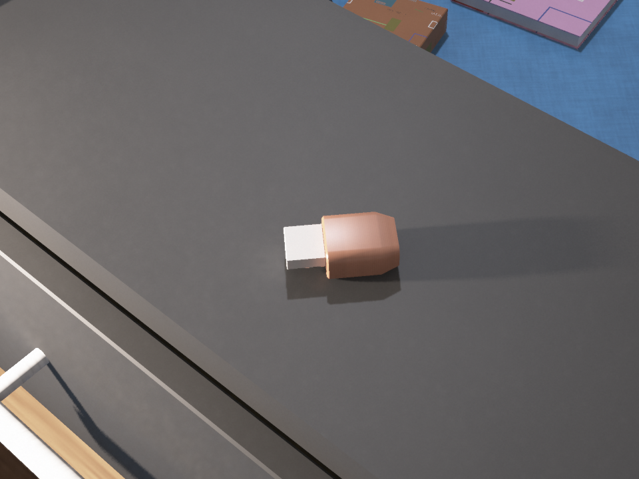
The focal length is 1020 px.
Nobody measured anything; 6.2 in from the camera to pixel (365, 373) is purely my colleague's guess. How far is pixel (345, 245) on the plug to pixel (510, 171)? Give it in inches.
2.9 in
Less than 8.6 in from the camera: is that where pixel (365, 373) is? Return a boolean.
False
